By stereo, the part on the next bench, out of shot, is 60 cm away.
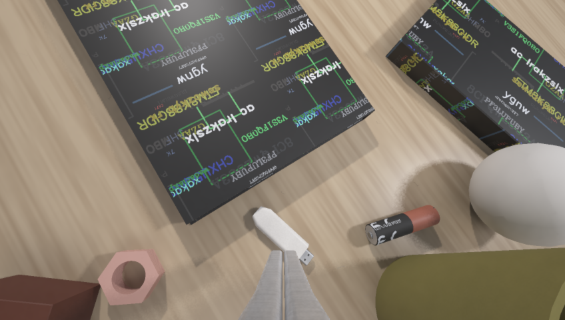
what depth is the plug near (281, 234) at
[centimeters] ~16.2 cm
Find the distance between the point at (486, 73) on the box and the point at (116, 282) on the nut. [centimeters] ~29.4 cm
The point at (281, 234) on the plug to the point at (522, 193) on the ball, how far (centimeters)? ~14.3 cm
